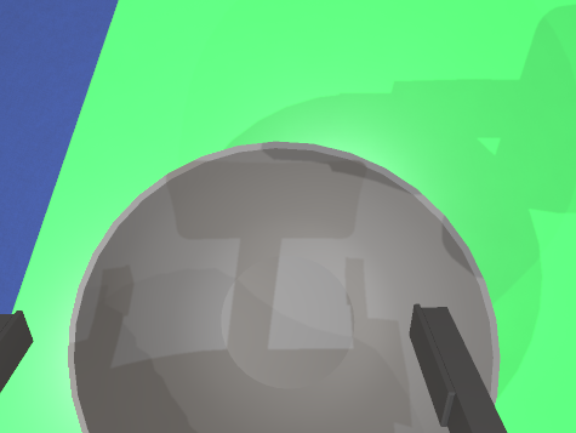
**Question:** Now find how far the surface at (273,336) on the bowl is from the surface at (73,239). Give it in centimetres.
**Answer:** ~13.6 centimetres

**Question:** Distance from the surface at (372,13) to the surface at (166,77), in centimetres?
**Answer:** ~12.9 centimetres

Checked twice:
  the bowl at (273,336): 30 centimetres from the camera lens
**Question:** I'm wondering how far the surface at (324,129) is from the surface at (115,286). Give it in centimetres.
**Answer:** ~15.8 centimetres

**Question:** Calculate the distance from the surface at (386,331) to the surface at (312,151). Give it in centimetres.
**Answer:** ~13.1 centimetres

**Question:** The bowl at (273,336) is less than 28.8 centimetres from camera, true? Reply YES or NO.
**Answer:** NO

